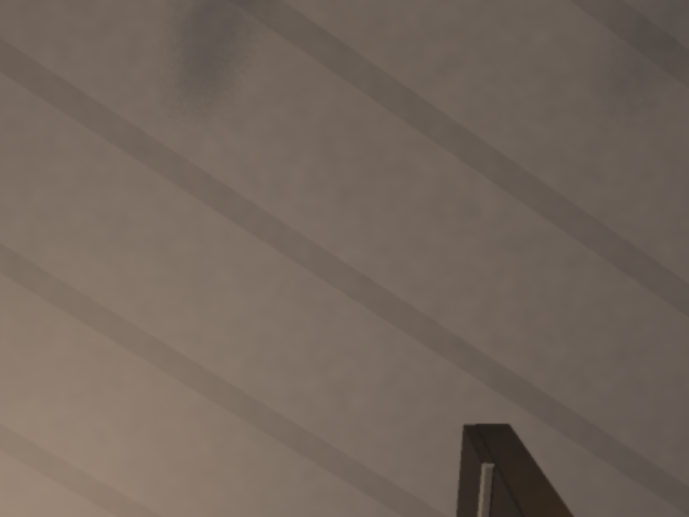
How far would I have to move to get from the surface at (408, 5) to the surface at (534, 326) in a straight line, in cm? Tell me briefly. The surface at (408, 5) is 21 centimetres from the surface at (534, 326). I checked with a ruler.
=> Straight line: 21 centimetres.
